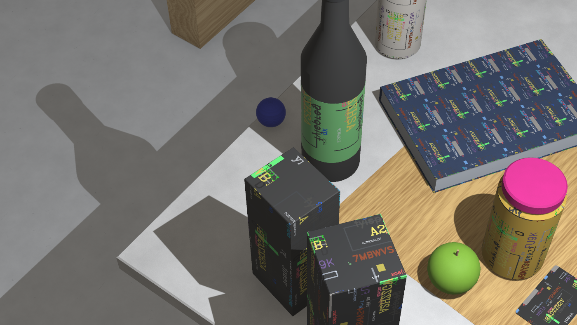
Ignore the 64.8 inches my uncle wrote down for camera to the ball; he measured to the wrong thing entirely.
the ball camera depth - 48.2 inches
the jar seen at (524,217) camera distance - 39.4 inches
